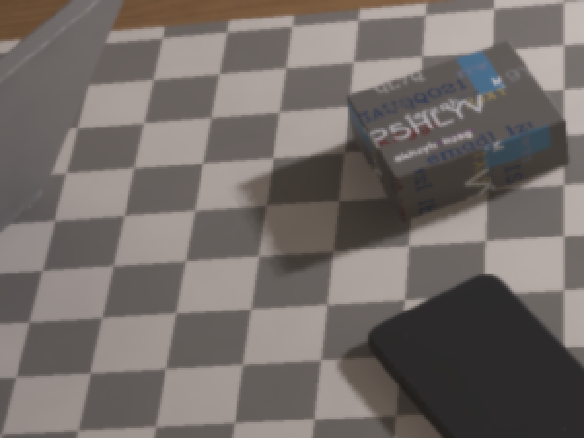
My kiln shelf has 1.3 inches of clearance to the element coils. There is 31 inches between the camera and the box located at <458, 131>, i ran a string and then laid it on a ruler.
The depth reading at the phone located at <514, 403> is 28 inches.
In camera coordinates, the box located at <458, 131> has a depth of 31 inches.
